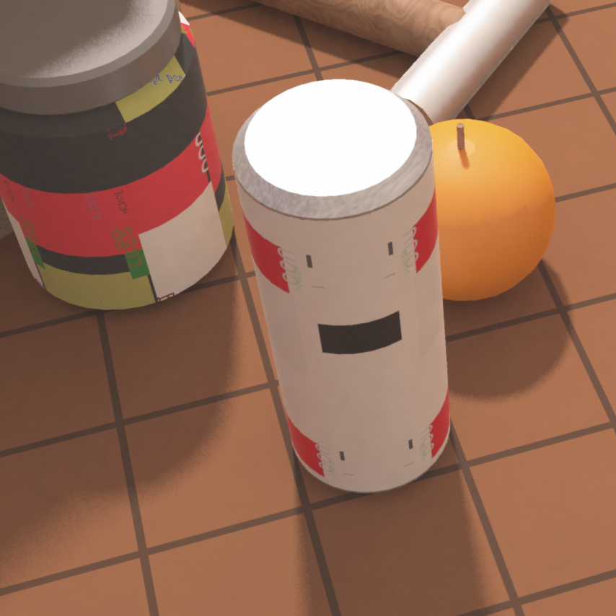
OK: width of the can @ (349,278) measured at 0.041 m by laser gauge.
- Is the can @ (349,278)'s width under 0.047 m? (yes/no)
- Yes
